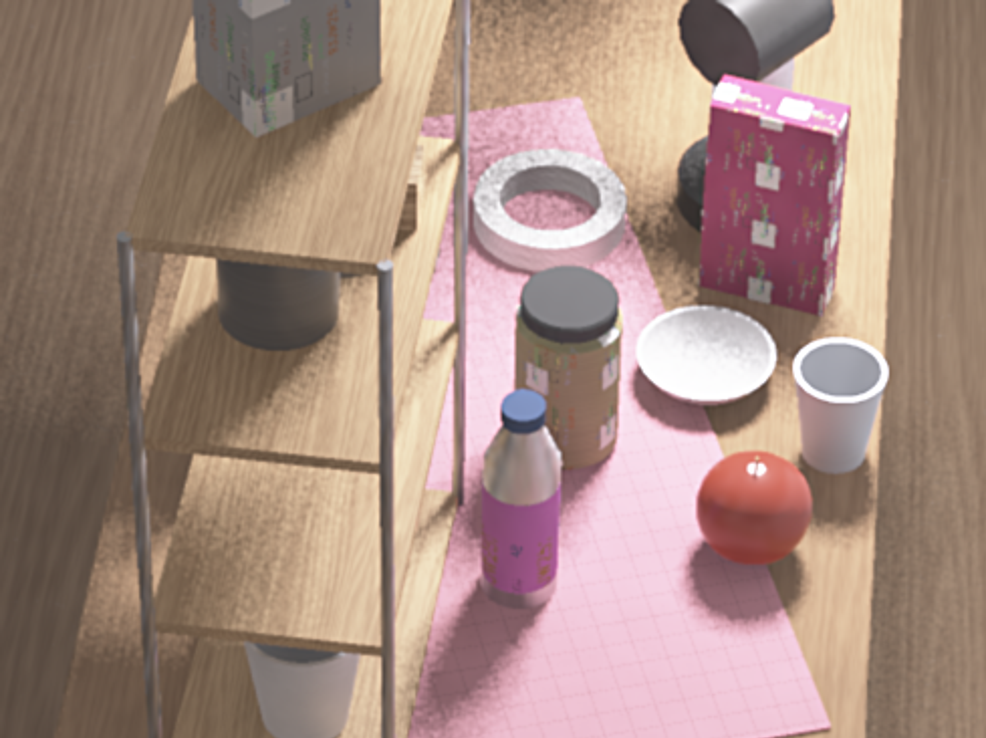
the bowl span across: 10 cm
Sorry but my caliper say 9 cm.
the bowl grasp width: 9 cm
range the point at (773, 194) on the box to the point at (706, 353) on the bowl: 11 cm
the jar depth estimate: 280 cm
